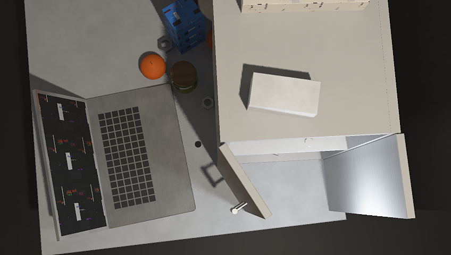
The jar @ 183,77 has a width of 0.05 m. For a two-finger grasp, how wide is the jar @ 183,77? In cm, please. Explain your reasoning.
Physical span = 5.0 cm (given)
Answer: 5.0 cm
